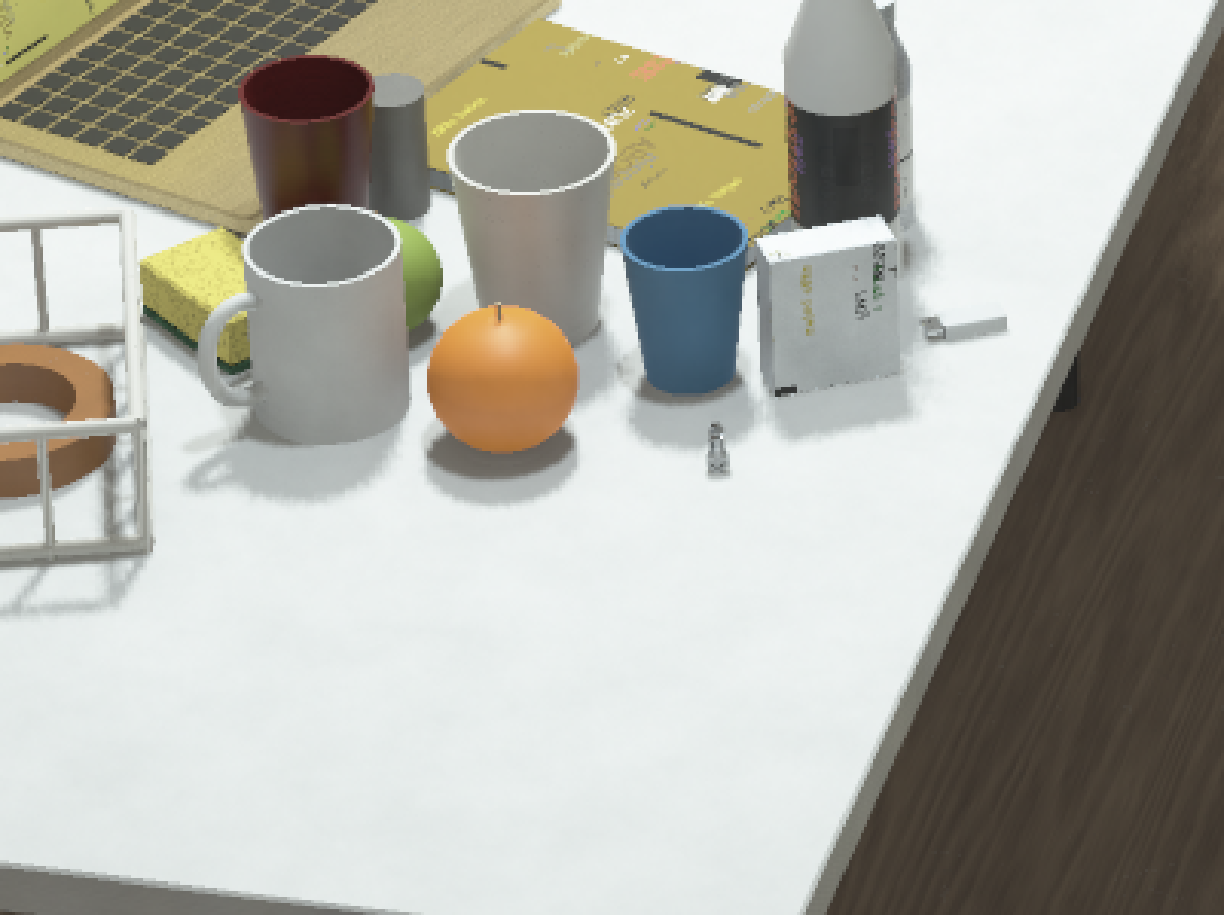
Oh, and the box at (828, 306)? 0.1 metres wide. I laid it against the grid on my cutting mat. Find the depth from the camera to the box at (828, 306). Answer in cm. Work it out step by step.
Physical span = 10.0 cm (given)
Opposite edges: (757, 309), (895, 303)
Span in the image = √((895 - 757)² + (309 - 303)²) = 138 px
Focal length ≈ 8800 px
Depth = focal length · physical span / span in the image = 8800 · 10.0 / 138 = 637.7 cm
